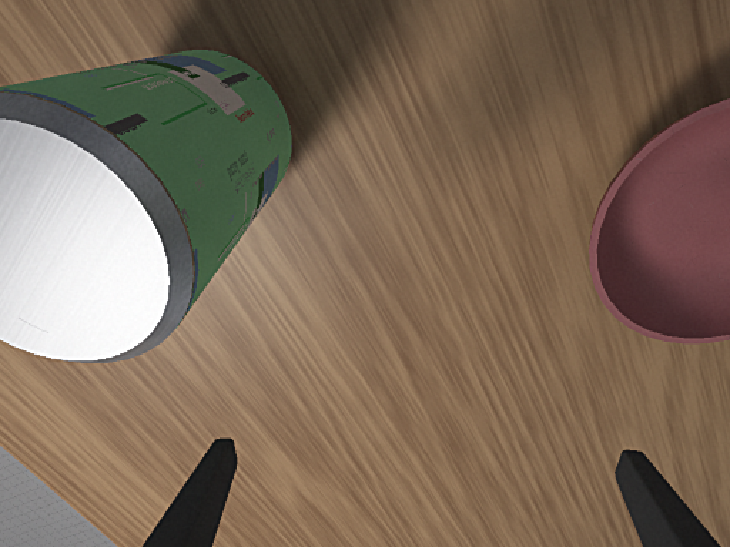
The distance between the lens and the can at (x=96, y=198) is 10.4 centimetres.
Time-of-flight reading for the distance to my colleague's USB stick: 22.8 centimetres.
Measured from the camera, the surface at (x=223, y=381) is 28.4 centimetres away.
